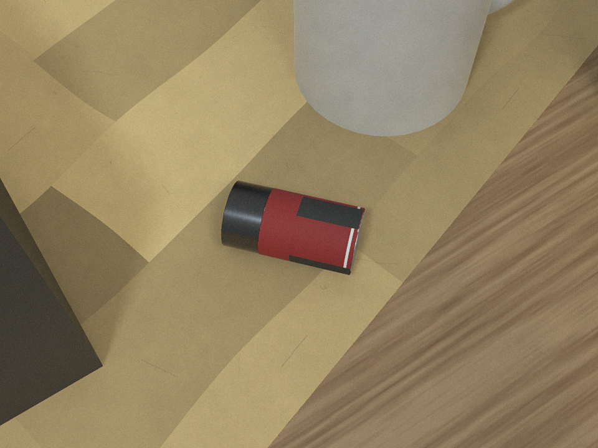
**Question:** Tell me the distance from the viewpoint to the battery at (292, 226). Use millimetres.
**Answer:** About 276 millimetres.

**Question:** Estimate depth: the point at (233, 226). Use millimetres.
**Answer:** About 279 millimetres.

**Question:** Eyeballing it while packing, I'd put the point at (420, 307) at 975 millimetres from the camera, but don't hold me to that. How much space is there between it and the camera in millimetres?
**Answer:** About 288 millimetres.

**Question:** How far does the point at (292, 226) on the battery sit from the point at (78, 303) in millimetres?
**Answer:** About 87 millimetres.

